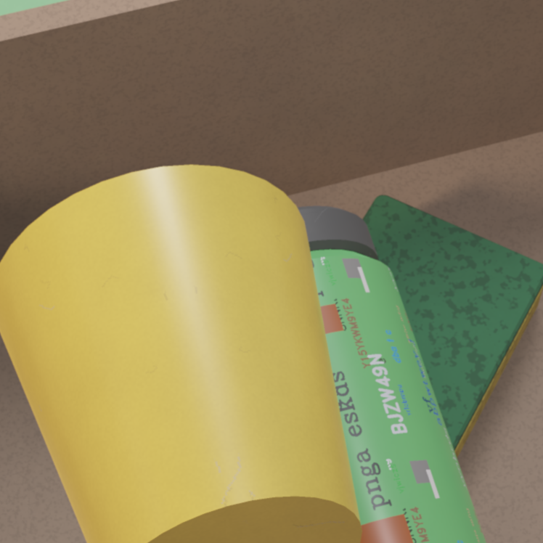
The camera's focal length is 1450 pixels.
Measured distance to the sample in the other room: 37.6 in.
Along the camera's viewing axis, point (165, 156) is 19.5 in out.
